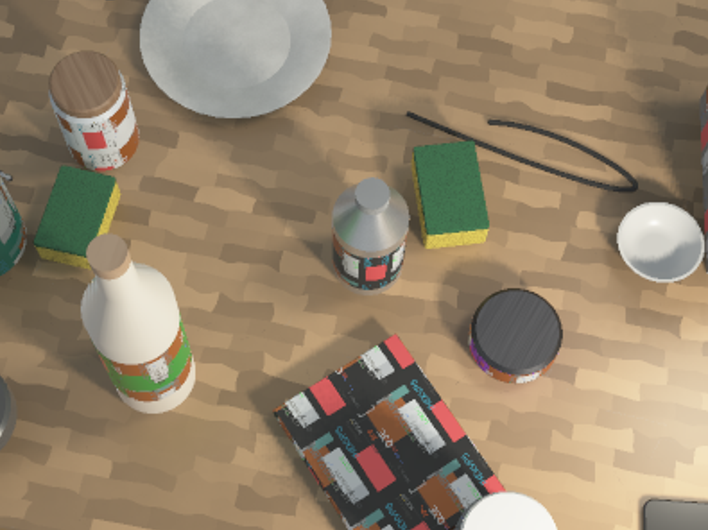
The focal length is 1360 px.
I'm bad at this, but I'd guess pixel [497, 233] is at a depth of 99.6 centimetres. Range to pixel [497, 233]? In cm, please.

133.2 centimetres

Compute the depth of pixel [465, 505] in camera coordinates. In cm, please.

121.2 centimetres

